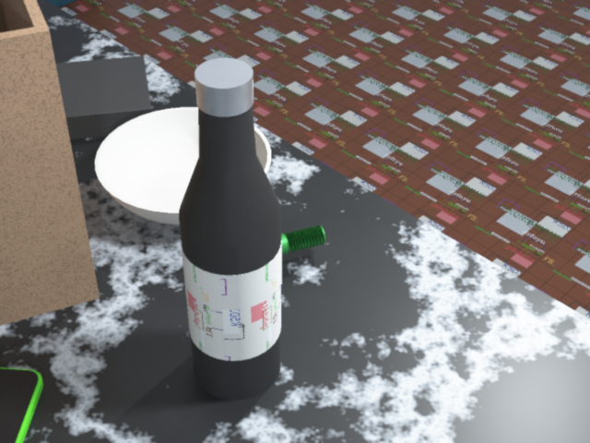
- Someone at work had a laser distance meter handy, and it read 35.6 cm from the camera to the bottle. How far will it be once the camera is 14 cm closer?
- 21.6 cm
